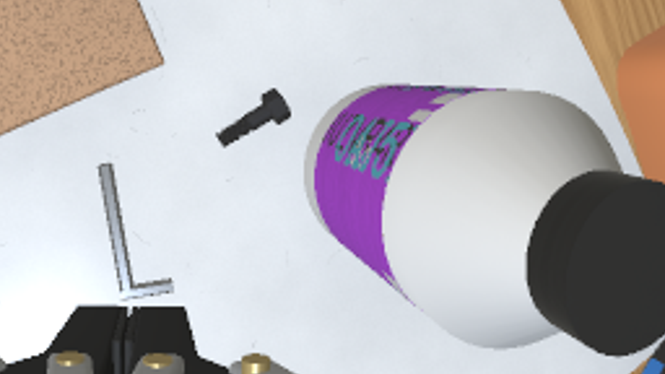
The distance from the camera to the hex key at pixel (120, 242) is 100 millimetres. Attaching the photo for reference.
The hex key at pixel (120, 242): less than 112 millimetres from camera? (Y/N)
Y
